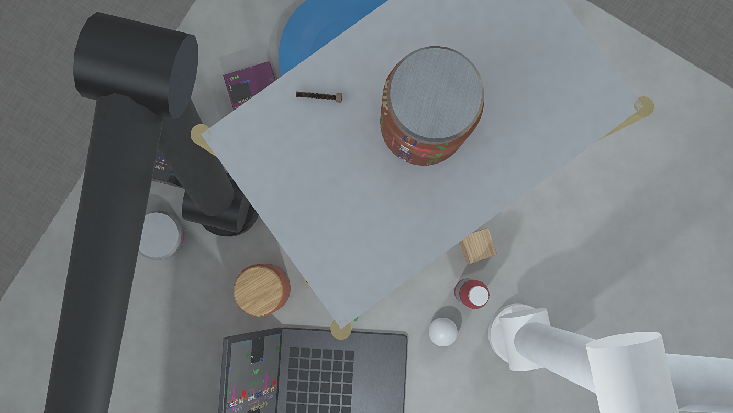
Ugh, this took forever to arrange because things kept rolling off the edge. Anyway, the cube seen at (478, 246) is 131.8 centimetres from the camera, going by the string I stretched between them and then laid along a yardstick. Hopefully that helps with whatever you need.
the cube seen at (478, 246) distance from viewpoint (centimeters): 131.8
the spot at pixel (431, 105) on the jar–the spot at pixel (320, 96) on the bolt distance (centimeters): 14.4
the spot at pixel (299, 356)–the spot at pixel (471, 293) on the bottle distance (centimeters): 34.2
